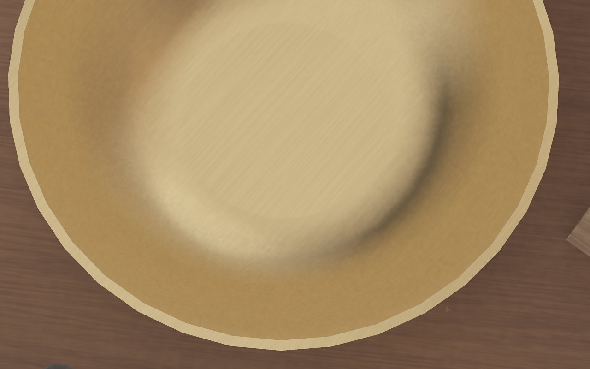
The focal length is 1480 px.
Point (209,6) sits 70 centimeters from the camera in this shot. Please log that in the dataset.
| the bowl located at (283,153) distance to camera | 68 centimeters. |
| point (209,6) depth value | 70 centimeters. |
